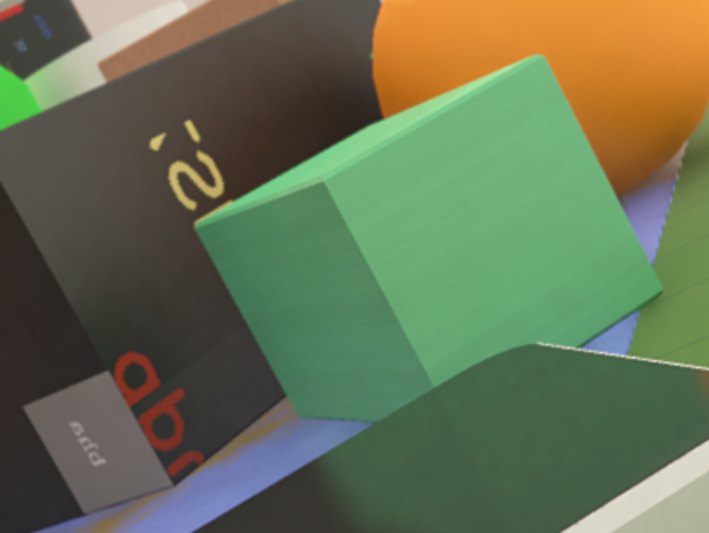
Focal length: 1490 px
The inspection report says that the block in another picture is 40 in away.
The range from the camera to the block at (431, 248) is 8 in.
